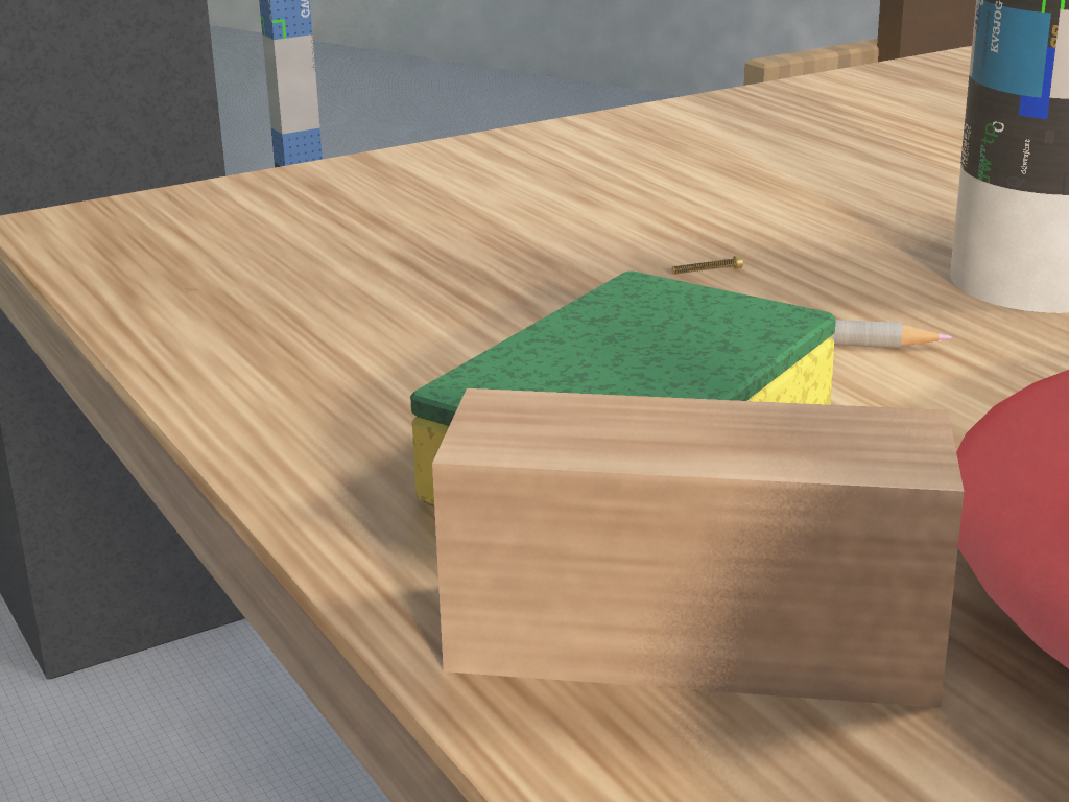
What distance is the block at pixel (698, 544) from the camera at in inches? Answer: 12.4 inches
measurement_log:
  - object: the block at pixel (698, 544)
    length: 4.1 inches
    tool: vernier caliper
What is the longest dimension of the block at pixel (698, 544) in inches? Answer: 4.1 inches
